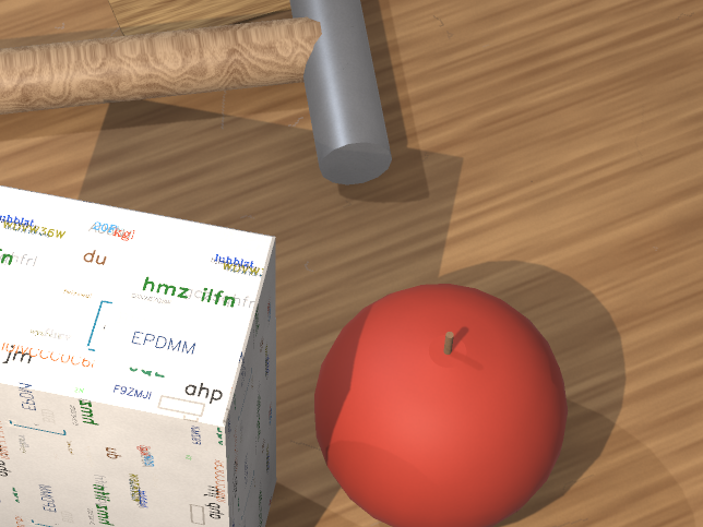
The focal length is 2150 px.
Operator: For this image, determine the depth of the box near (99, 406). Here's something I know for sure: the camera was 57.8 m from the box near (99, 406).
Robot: That 57.8 m doesn't fit this picture. I'd estimate 57.8 cm.
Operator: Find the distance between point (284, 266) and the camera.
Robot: around 78.3 cm
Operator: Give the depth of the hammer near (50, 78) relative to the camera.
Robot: around 79.5 cm
